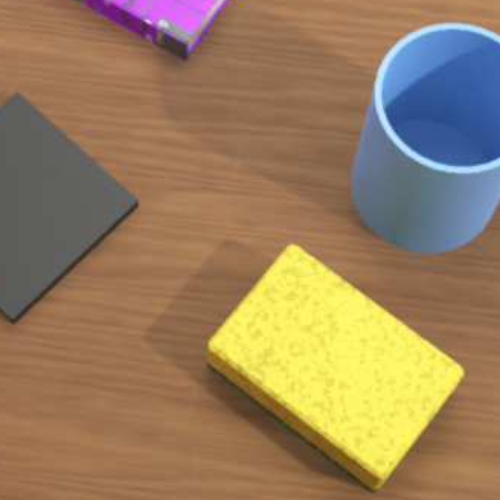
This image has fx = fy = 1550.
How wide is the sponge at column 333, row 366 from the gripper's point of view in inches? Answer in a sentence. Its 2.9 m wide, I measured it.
About 2.9 in, going by the photo. Is 2.9 m a typo?
